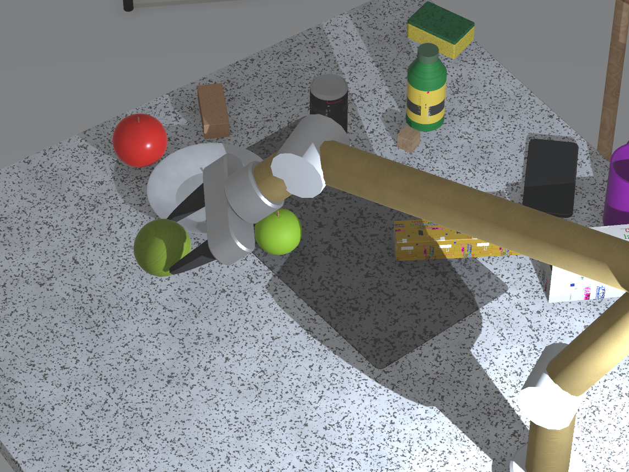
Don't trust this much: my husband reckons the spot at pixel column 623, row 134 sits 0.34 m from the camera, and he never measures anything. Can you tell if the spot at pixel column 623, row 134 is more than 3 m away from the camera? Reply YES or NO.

YES

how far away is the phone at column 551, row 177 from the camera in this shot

3.23 m

